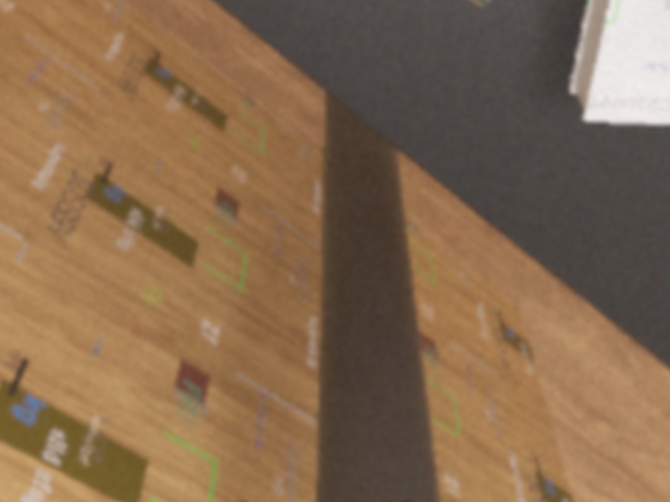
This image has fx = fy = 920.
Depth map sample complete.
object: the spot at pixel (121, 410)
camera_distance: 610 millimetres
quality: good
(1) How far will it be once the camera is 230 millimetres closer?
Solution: 380 millimetres
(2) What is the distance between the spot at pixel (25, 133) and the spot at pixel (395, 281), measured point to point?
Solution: 330 millimetres
